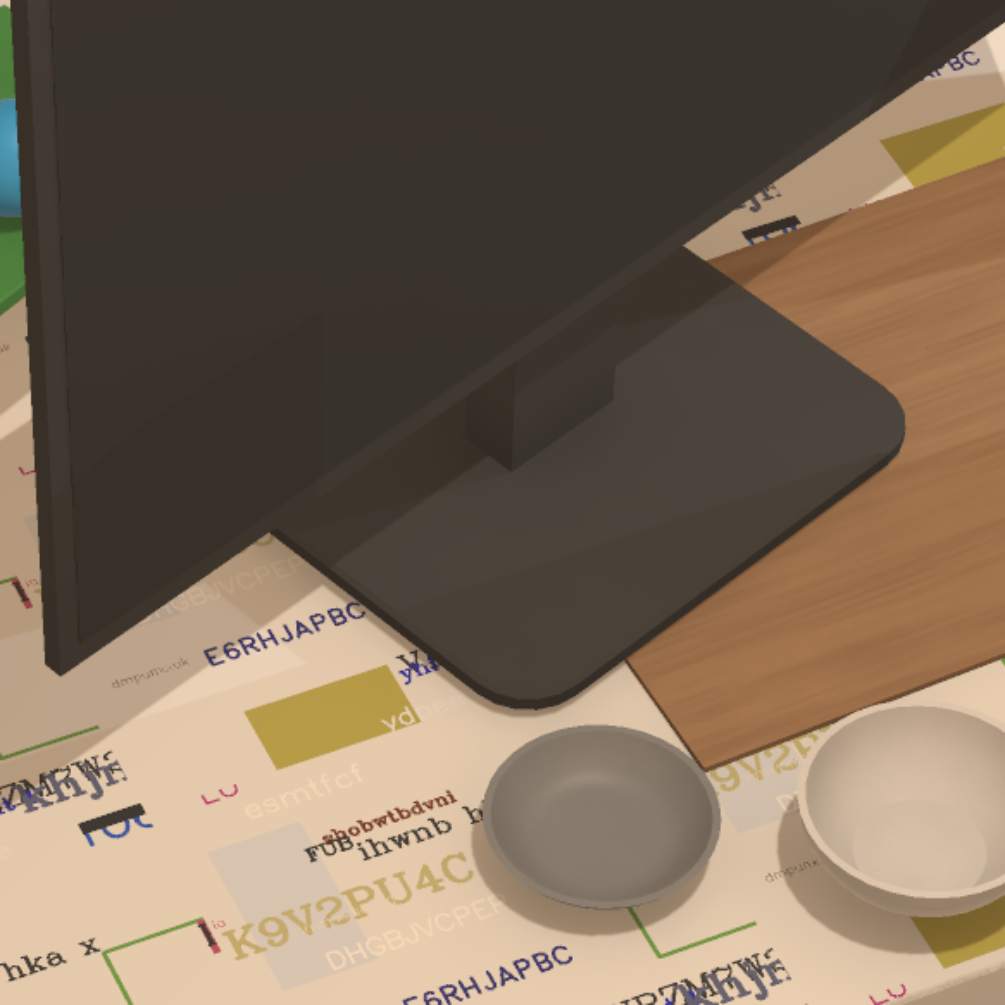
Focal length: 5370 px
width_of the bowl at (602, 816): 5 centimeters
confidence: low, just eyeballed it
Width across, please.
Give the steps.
Distance from the camera ≈ 191.0 cm
Opposite edges: (483, 817), (719, 817)
Size in pixels = 719 - 483 = 236 px
Real size = distance from the camera · size in pixels / focal length = 191.0 · 236 / 5370 = 8.4 cm
